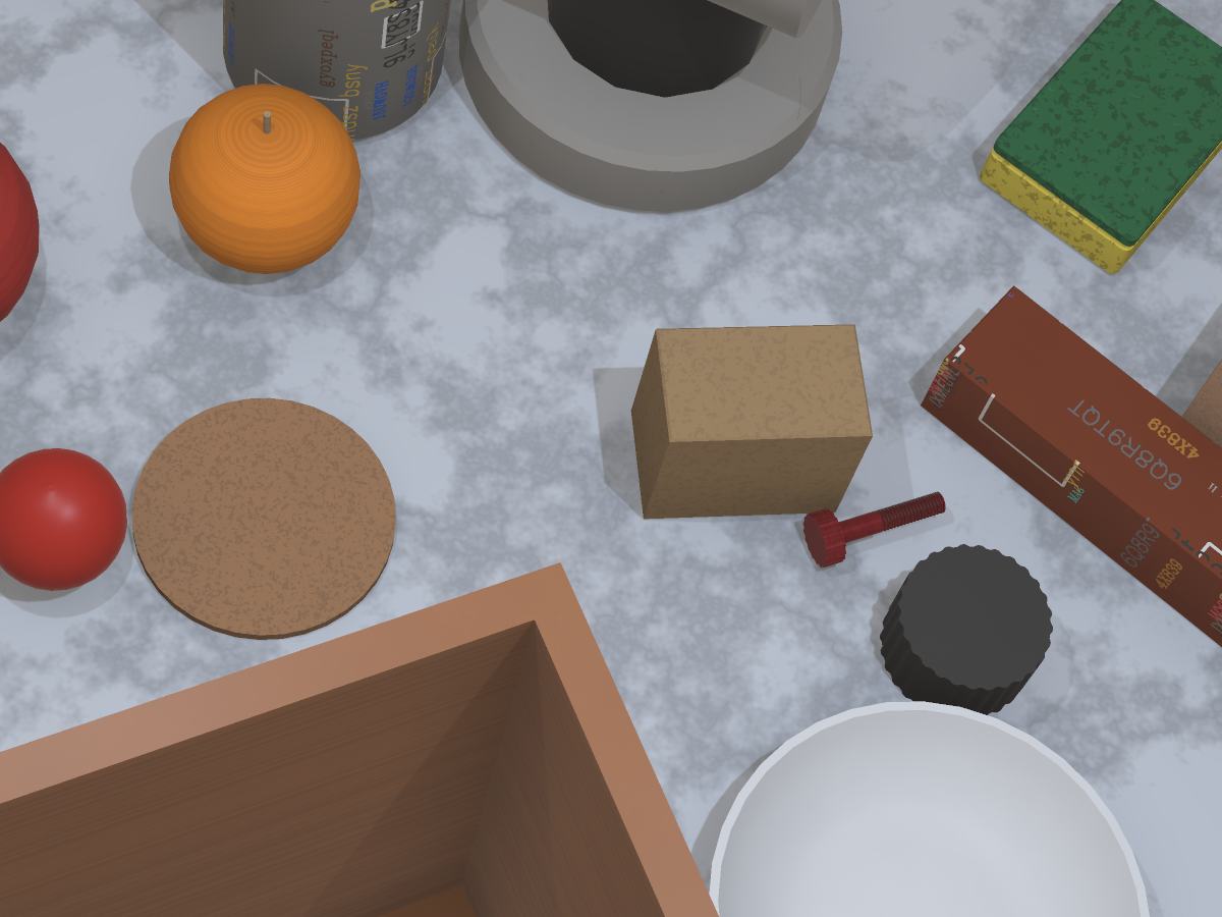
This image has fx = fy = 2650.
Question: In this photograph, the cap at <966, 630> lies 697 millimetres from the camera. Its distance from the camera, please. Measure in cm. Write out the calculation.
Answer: Depth = 69.7 cm (given)
No estimate is needed, so the answer is 69.7 cm.
